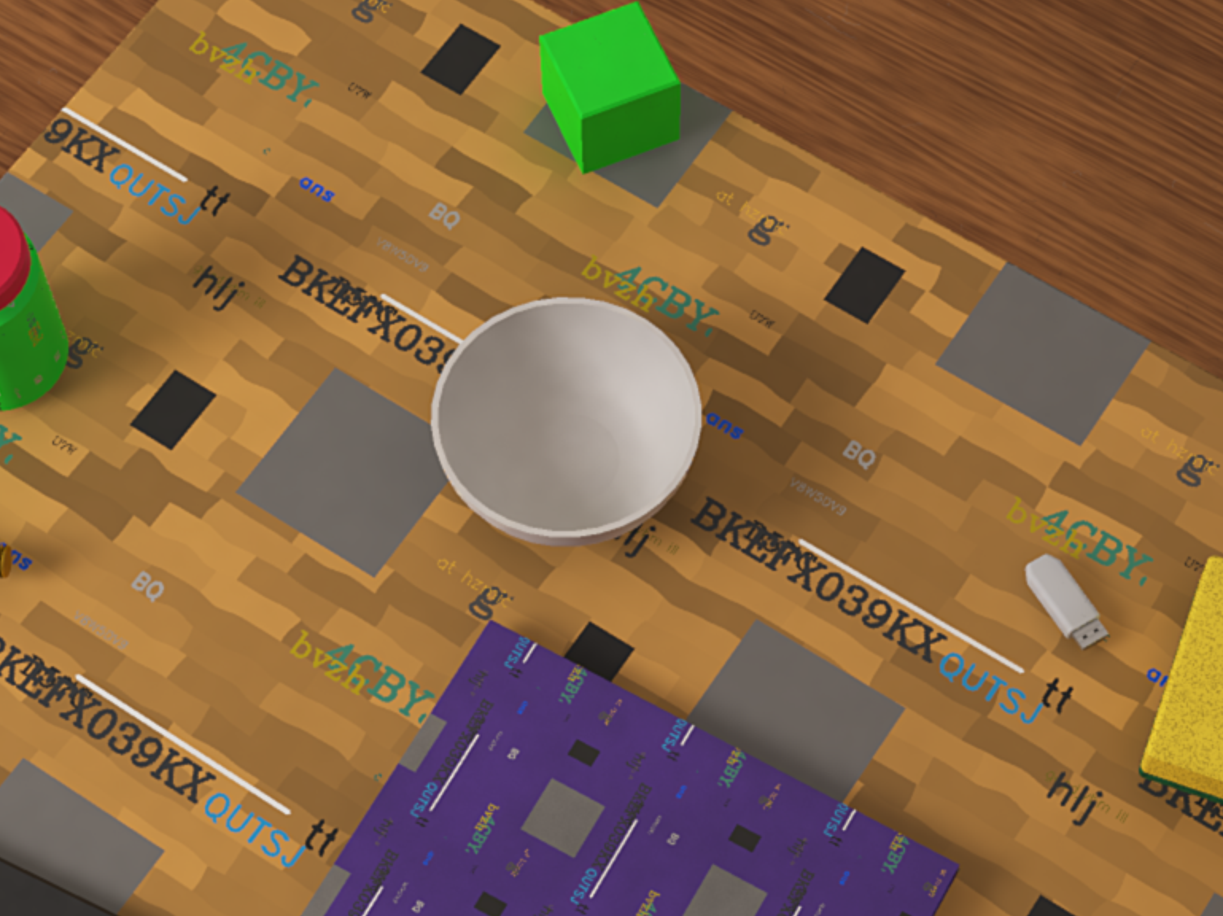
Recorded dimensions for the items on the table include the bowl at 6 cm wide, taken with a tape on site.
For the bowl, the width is 6 cm.
